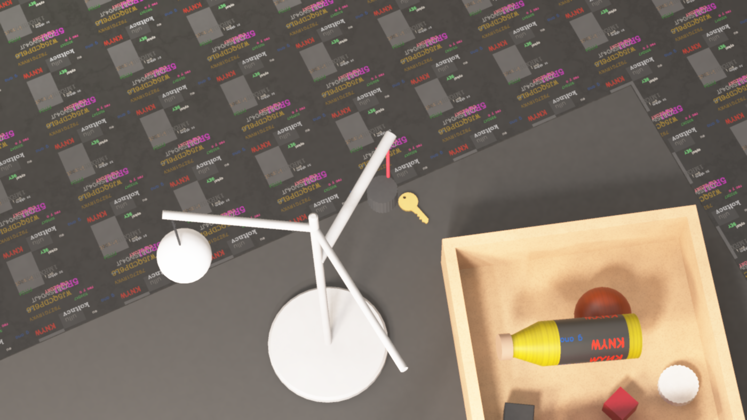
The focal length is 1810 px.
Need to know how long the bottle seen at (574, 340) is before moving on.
0.17 meters
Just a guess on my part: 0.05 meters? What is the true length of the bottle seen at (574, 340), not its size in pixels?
0.17 meters
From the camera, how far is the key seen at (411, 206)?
2.2 meters
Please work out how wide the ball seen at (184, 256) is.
0.06 meters
